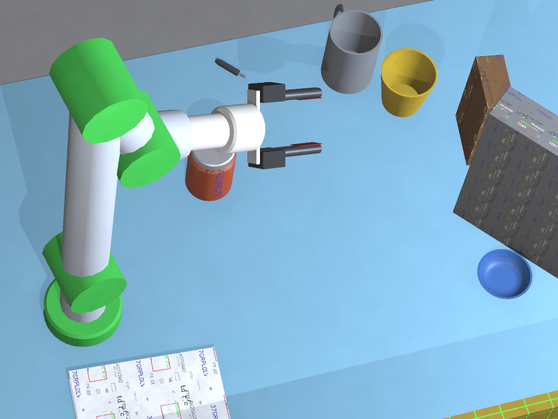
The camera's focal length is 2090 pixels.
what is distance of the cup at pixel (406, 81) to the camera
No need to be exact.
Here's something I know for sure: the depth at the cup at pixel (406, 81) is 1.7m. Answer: 1.7m
